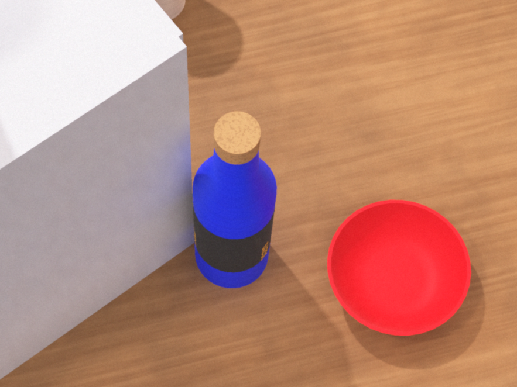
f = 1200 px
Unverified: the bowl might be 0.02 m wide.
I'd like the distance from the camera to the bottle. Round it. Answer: Roughly 0.83 m.
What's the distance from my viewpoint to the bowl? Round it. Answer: It's roughly 0.98 m from the lens.
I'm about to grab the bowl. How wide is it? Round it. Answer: I'd put it at 0.11 m.
